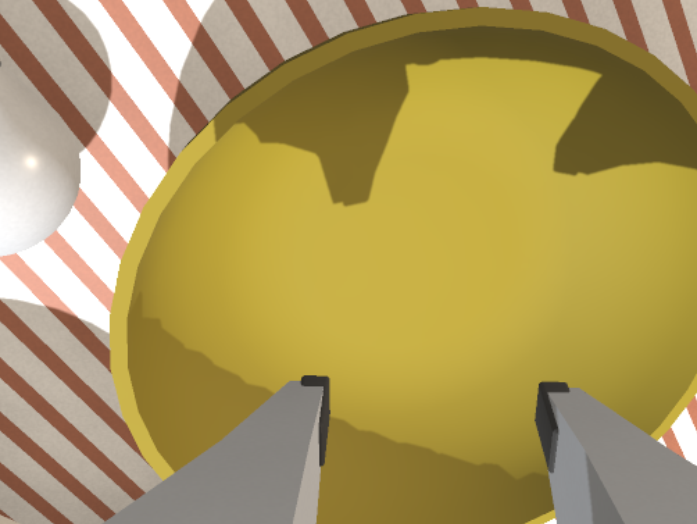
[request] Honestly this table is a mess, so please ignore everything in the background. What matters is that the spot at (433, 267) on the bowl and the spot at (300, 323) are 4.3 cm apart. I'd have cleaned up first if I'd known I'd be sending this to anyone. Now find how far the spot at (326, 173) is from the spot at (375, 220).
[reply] About 2.1 cm
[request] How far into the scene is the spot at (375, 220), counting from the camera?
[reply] About 23.3 cm
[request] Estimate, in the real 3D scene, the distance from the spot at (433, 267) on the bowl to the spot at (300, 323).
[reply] 4.3 cm
